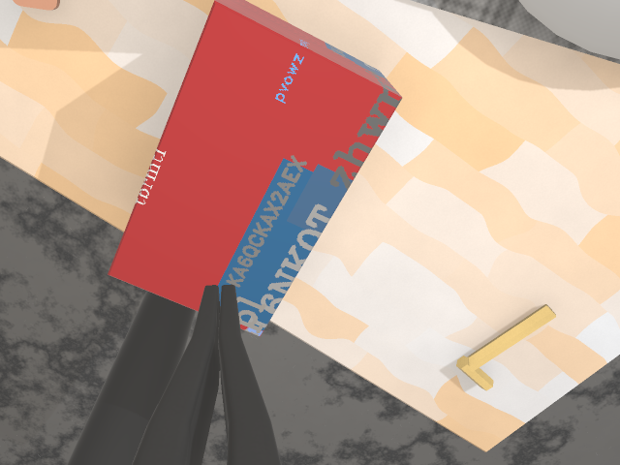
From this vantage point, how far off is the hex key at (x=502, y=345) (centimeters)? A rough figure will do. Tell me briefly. Depth: 30 centimetres.
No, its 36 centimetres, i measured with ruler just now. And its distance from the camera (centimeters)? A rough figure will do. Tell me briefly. 36 centimetres, going by the figure you gave.
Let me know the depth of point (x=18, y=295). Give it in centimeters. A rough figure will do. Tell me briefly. Depth: 137 centimetres.
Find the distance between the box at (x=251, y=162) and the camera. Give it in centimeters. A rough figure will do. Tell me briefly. Depth: 23 centimetres.
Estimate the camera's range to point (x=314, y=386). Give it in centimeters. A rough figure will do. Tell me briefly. That's 154 centimetres.
